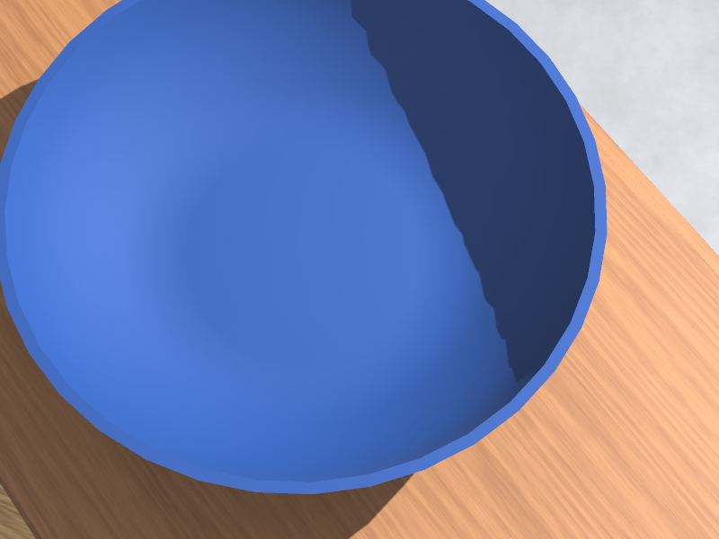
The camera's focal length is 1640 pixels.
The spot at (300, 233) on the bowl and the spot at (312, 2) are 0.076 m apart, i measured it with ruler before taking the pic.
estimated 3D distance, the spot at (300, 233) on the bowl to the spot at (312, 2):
0.076 m.
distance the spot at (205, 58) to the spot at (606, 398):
0.169 m.
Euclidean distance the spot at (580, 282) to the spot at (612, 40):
1.885 m.
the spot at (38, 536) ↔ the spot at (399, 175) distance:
0.691 m.
